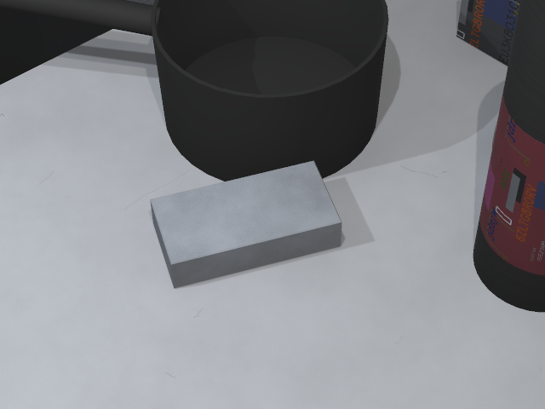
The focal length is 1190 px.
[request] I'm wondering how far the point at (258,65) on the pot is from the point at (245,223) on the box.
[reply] about 186 millimetres
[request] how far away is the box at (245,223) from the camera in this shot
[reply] about 815 millimetres
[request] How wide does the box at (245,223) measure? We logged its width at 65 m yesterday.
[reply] Roughly 65 millimetres. The 65 m figure must have the wrong number or unit.
